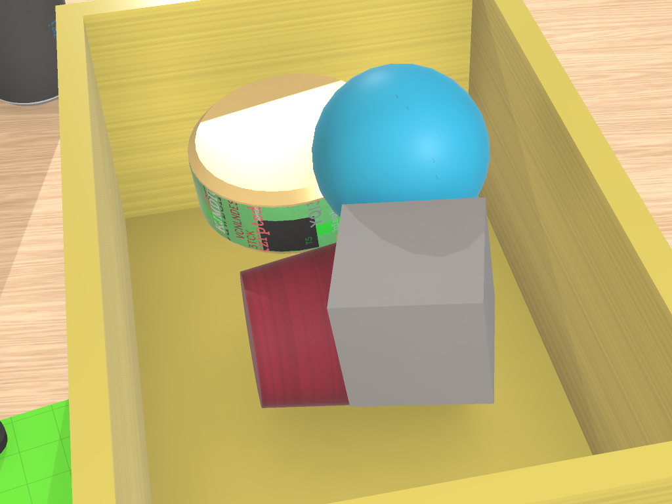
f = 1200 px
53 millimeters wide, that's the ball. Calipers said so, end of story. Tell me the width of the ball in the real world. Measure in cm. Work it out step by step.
Physical size: about 5.3 cm (as stated)
There's nothing to calculate: the width is 5.3 cm.
